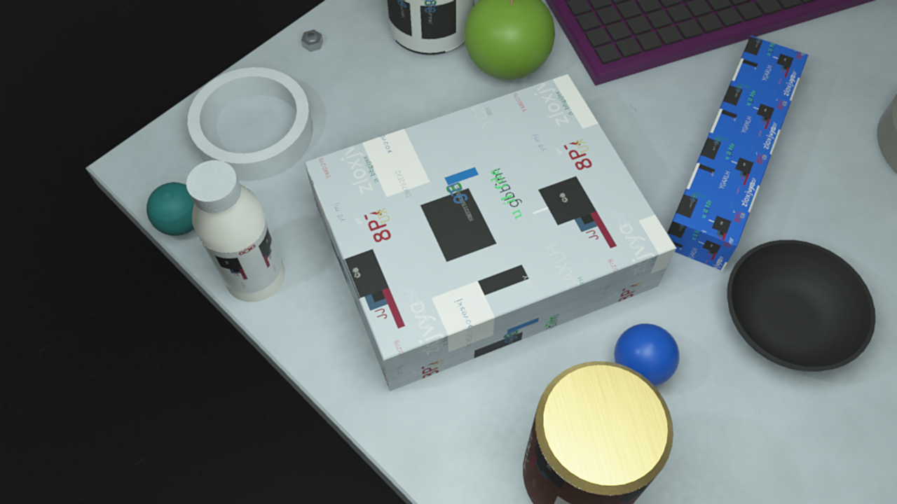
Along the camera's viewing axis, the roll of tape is 0.69 meters out.
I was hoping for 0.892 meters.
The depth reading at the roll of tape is 0.69 meters.
